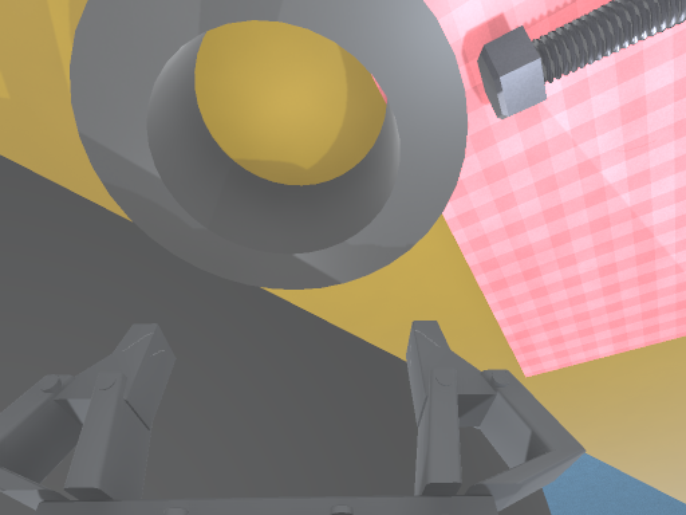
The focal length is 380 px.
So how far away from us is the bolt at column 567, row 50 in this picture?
About 123 millimeters from the camera.

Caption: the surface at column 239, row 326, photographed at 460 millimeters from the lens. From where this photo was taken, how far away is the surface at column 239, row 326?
That's 460 millimeters.

